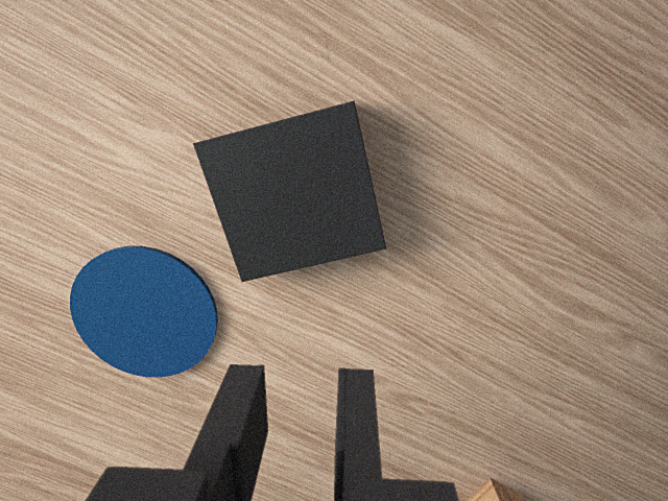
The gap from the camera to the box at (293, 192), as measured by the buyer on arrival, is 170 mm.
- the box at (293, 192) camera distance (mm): 170
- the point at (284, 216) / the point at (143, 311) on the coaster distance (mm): 97
